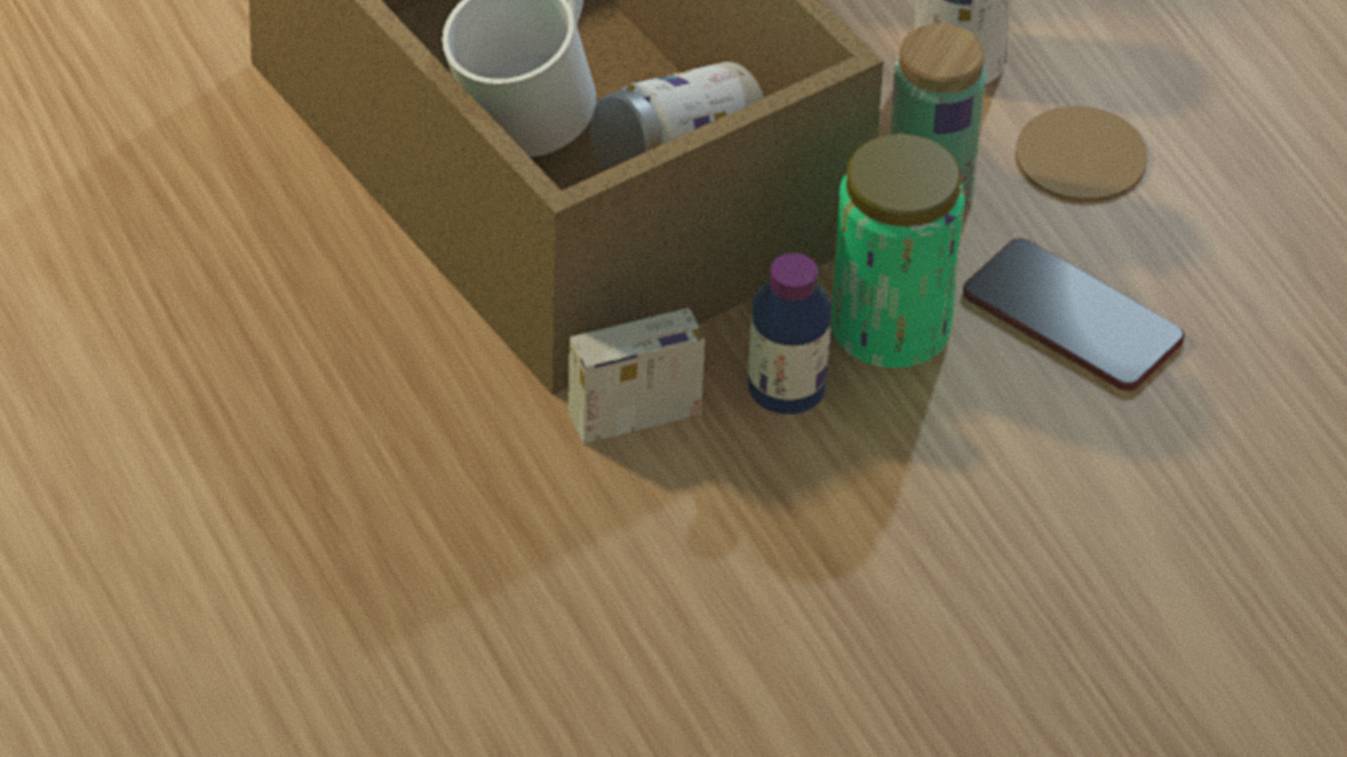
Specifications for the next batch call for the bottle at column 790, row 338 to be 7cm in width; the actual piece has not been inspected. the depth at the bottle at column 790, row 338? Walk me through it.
Real size ≈ 5.0 cm
Endpoints: (752, 331), (828, 336)
Size in the image = sqrt((828 - 752)^2 + (336 - 331)^2) = 76 px
Focal length ≈ 5120 px
Depth = focal length * real size / size in the image = 5120 * 5.0 / 76 = 336.8 cm
